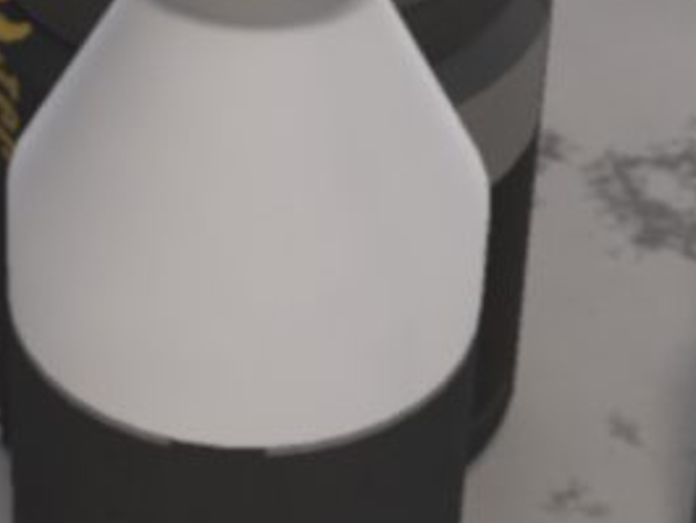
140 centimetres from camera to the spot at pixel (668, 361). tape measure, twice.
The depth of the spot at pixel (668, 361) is 140 centimetres.
